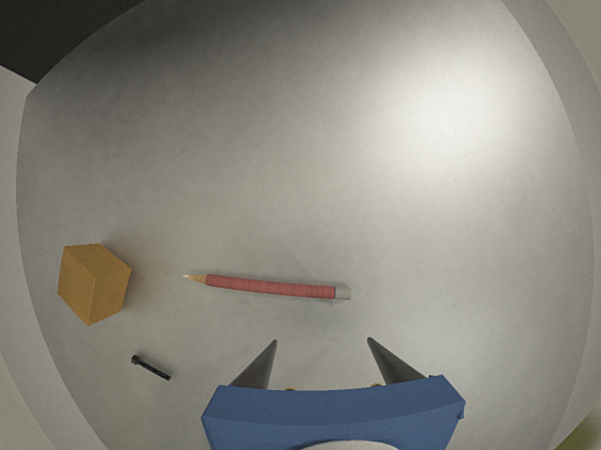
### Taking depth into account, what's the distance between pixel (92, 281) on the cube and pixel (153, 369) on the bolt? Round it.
11 centimeters.

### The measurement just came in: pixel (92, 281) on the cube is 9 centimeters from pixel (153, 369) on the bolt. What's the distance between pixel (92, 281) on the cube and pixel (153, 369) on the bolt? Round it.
9 centimeters.

